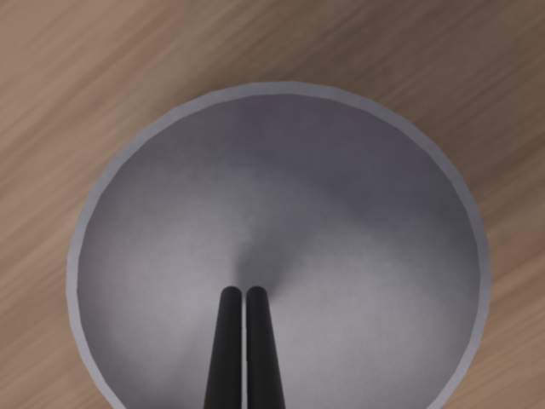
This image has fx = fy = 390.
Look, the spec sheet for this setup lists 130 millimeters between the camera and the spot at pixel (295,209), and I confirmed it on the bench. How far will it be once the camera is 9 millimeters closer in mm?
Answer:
That comes to 121 millimeters.
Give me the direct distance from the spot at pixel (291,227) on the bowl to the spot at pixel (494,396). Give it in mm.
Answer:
It comes to 103 millimeters.
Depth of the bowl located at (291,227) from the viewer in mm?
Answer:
That's 131 millimeters.
